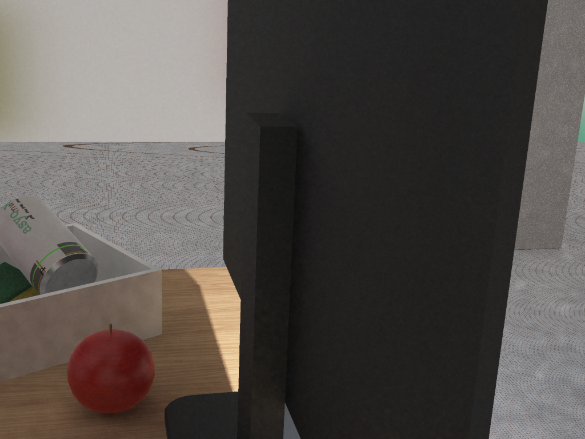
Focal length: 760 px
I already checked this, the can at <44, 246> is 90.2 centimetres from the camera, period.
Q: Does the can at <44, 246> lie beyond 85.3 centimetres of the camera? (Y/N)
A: Y
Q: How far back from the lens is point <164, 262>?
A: 343.1 centimetres
